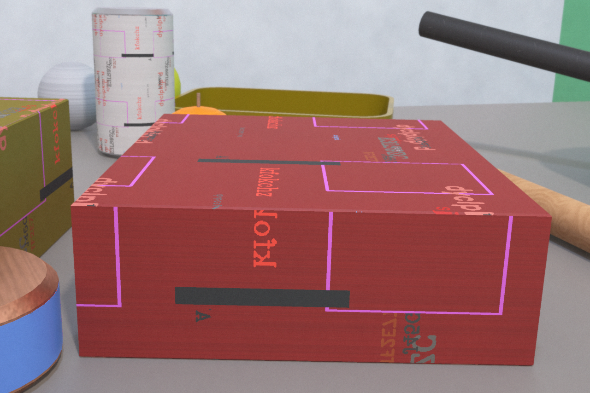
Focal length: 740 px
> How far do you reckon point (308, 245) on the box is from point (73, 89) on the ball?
Around 488mm
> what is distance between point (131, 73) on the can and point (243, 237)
Around 357mm
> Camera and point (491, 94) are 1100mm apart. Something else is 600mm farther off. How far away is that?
1700mm
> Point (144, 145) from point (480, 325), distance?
Around 184mm
